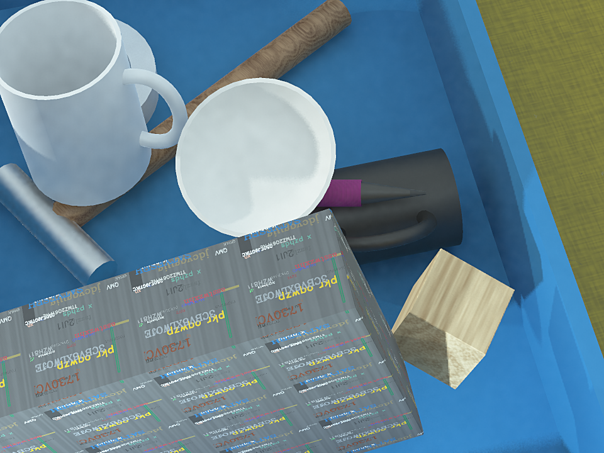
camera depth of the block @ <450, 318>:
956 millimetres.
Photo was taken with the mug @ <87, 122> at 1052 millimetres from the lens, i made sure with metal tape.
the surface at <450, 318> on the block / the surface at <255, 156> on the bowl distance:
185 millimetres.
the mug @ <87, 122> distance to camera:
1052 millimetres.
